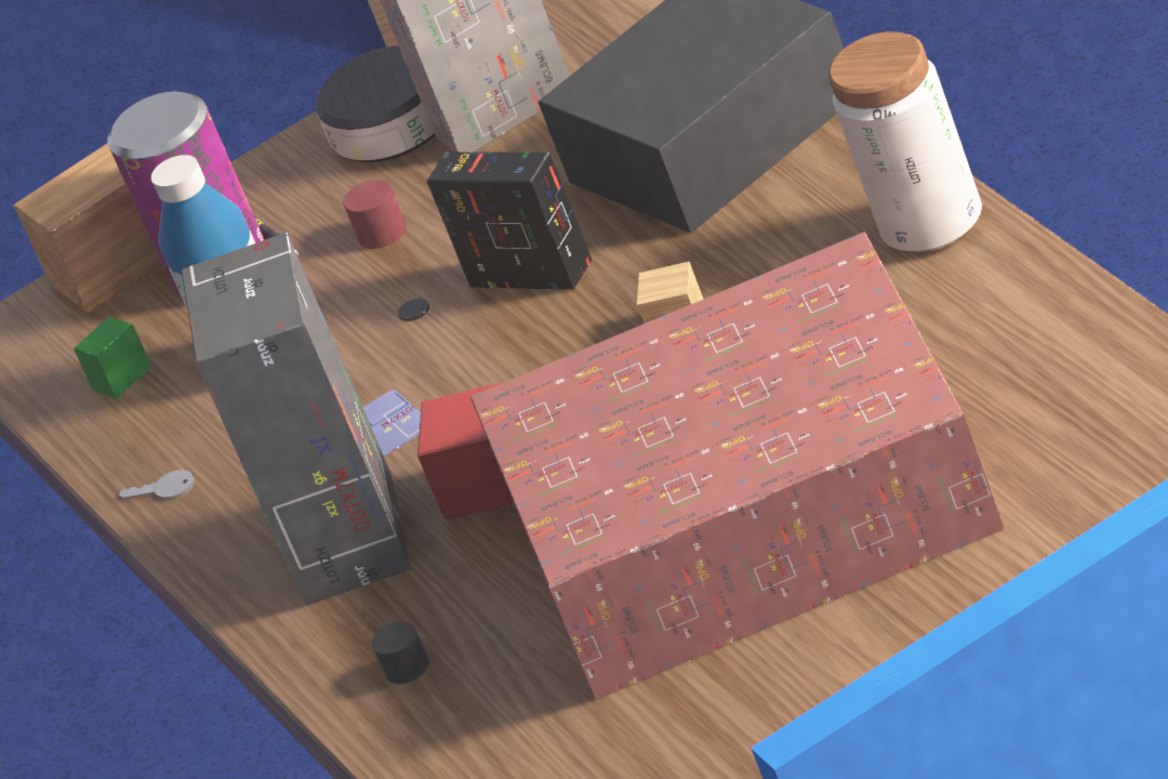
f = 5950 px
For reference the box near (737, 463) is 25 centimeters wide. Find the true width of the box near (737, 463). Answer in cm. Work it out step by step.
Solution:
True span = 25.0 cm (your figure)
No estimate is needed, so the answer is 25.0 cm.
